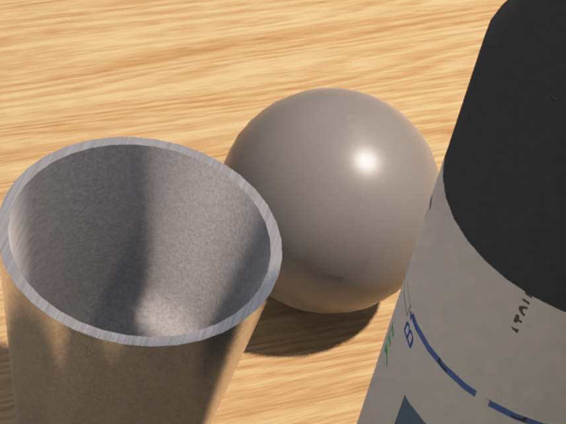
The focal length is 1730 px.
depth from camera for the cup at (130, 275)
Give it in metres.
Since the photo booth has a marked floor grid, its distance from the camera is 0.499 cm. Roughly 0.499 m. The 0.499 cm figure must have the wrong number or unit.
